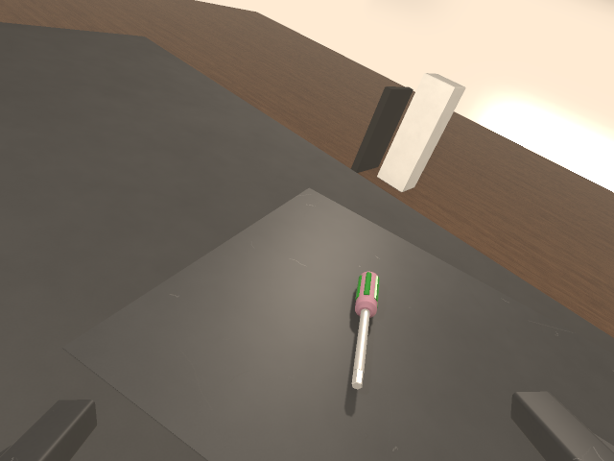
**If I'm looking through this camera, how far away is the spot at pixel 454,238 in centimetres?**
45.7 centimetres.

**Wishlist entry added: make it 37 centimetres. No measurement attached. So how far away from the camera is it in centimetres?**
45.7 centimetres.

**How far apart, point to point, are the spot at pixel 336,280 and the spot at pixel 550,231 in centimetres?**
264.7 centimetres.

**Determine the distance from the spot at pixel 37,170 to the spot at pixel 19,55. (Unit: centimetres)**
25.3 centimetres.

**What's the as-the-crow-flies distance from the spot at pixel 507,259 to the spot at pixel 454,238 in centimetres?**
180.5 centimetres.

